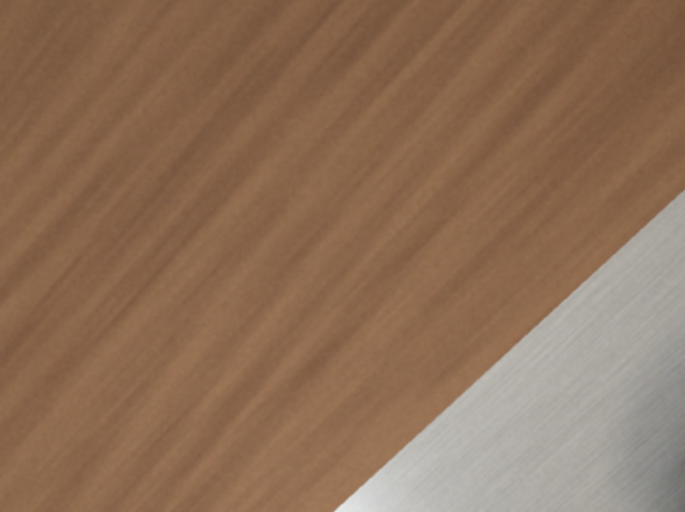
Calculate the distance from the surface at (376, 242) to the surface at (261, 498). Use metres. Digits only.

0.104

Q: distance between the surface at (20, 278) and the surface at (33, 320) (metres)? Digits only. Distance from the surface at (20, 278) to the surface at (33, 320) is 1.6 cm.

0.016

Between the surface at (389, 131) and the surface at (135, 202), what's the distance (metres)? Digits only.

0.087

